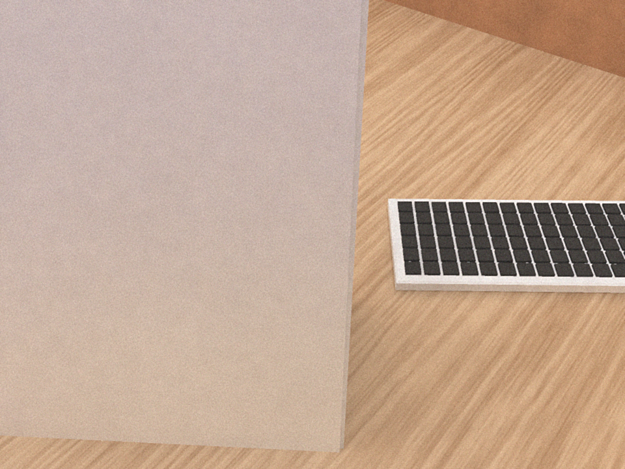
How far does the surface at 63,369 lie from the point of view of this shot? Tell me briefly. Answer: 49.7cm from the camera.
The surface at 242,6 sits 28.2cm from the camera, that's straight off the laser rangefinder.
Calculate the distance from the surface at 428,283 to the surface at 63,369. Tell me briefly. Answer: Straight line: 33.1cm.
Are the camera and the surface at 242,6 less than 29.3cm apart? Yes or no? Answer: Yes
